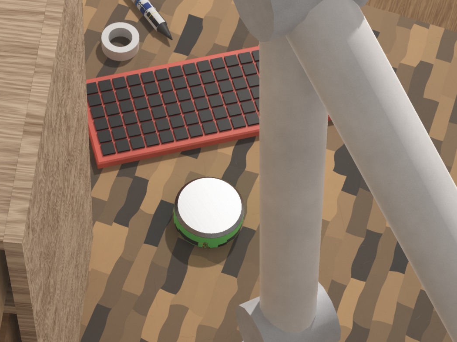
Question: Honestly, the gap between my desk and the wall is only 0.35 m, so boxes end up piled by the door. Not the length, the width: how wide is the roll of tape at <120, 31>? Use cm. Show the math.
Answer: Depth ≈ 157.8 cm
Edge pixels: (101, 41), (139, 41)
Span in the image = 139 - 101 = 38 px
Focal length ≈ 1190 px
True span = depth × span in the image / focal length = 157.8 × 38 / 1190 = 5.0 cm
